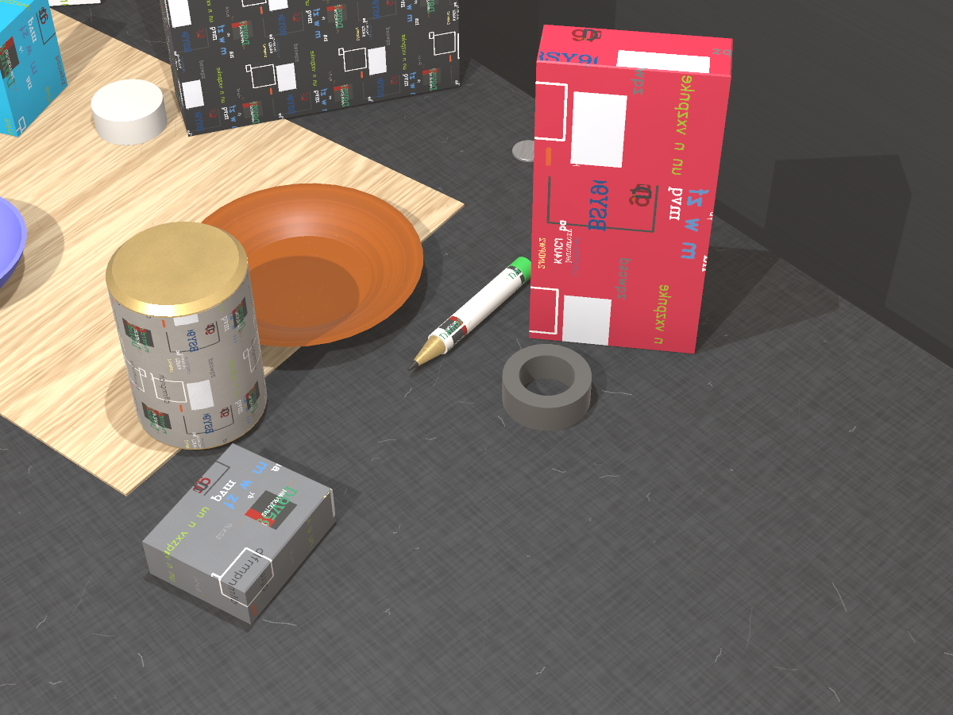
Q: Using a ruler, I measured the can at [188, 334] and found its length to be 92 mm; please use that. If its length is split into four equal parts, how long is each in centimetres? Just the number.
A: 2.3
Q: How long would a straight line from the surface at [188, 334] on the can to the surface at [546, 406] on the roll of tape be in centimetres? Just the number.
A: 14.8
